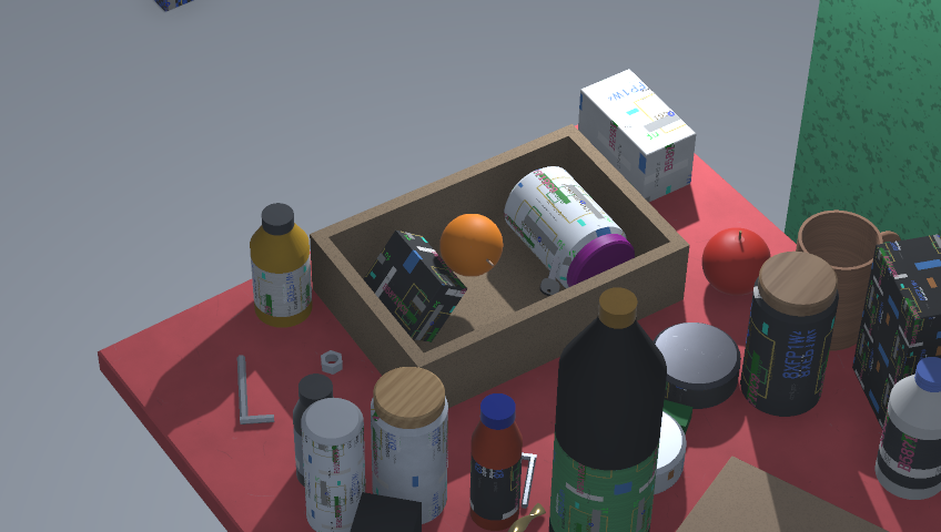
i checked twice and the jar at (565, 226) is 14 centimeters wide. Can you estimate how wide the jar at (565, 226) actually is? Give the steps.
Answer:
True size = 14.0 cm (your figure)
There's nothing to calculate: the width is 14.0 cm.
